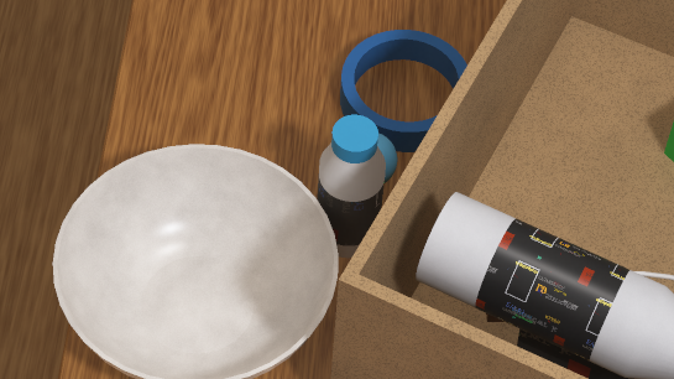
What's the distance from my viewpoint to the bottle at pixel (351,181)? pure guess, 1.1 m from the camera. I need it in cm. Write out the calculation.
Actual span ≈ 4.3 cm
Endpoints: (318, 183), (382, 188)
Apparent span = √((382 − 318)² + (188 − 183)²) = 64 px
Focal length ≈ 1910 px
Depth = focal length × actual span / apparent span = 1910 × 4.3 / 64 = 128.3 cm
